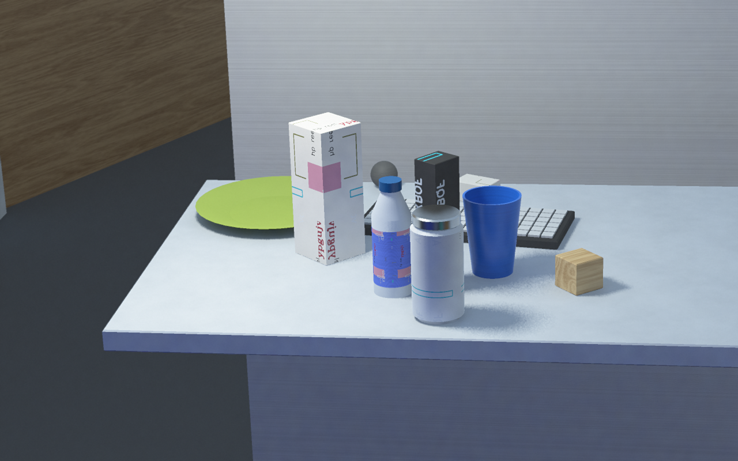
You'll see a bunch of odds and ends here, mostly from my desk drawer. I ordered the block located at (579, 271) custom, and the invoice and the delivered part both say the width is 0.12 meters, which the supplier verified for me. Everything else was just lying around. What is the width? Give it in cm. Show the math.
True span = 12.0 cm (given)
So the width is 12.0 cm.
